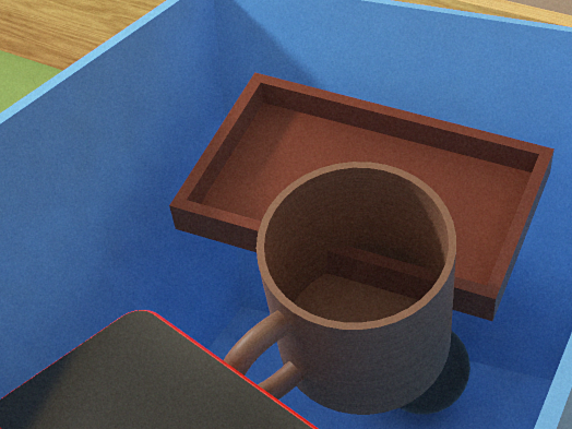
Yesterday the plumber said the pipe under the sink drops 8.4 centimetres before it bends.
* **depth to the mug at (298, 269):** 46.8 centimetres
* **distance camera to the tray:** 53.6 centimetres
